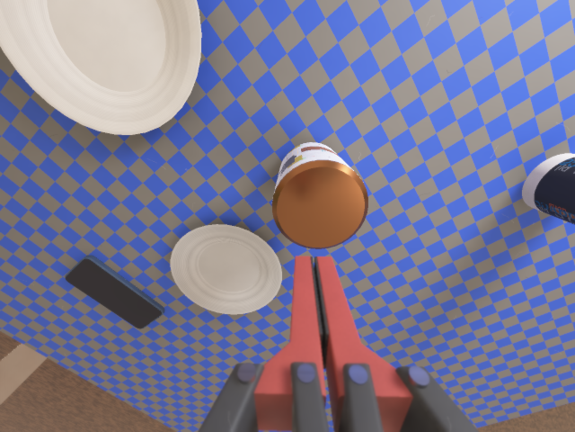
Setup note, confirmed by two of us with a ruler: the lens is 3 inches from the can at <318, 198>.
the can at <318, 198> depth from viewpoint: 3 inches
